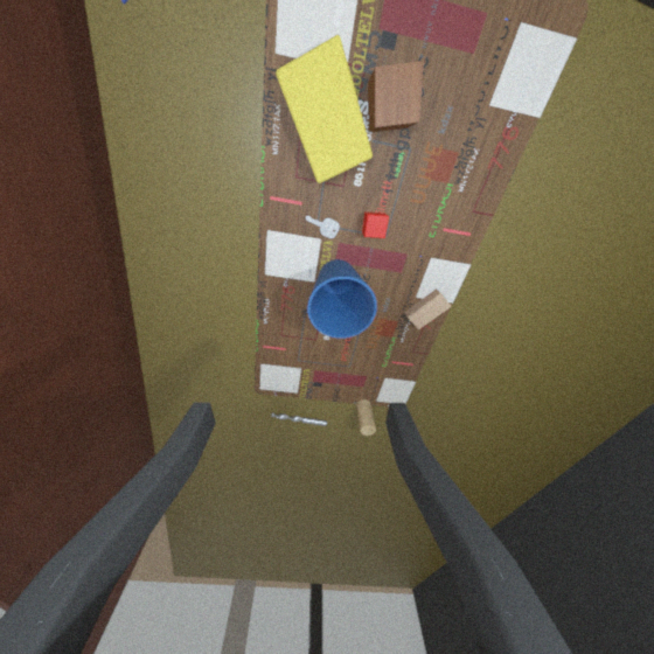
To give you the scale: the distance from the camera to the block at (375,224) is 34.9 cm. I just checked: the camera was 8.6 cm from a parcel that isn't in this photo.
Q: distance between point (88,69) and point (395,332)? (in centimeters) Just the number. 73.2
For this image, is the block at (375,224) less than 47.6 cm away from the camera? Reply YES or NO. YES.
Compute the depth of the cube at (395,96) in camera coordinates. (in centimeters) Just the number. 26.6
